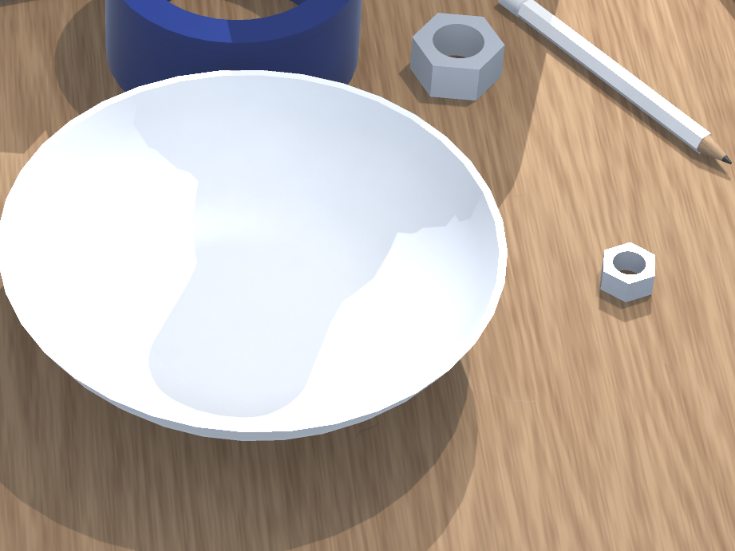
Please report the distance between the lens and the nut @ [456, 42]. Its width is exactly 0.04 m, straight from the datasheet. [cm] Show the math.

True size ≈ 4.0 cm, as given
Opposite edges: (411, 52), (502, 60)
Apparent size = √((502 - 411)² + (60 - 52)²) = 91 px
Focal length ≈ 3220 px
Distance = focal length · true size / apparent size = 3220 · 4.0 / 91 = 141.5 cm
